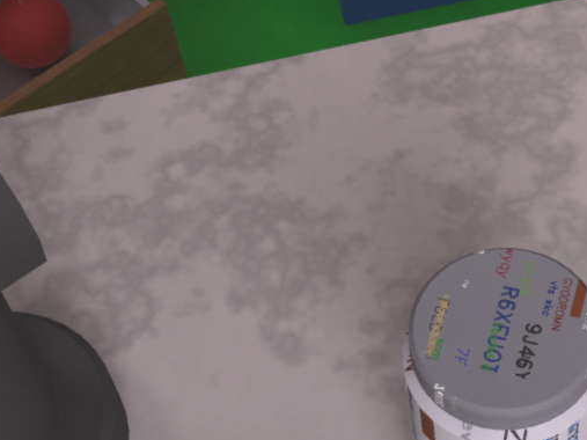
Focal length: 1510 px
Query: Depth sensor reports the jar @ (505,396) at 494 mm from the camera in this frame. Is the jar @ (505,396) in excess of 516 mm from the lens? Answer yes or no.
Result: no
